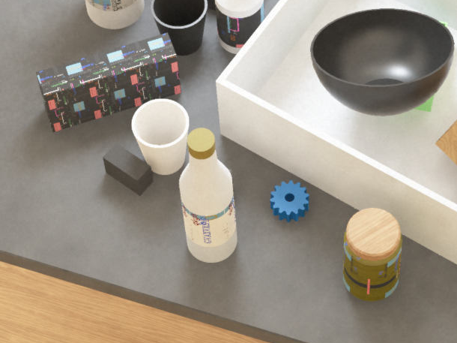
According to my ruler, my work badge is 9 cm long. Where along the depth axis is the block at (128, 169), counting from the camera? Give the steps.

Real span ≈ 6.6 cm
Edge pixels: (106, 154), (150, 184)
Apparent span = sqrt((150 - 106)^2 + (184 - 154)^2) = 53 px
Focal length ≈ 1650 px
Depth = focal length * real span / apparent span = 1650 * 6.6 / 53 = 205.5 cm
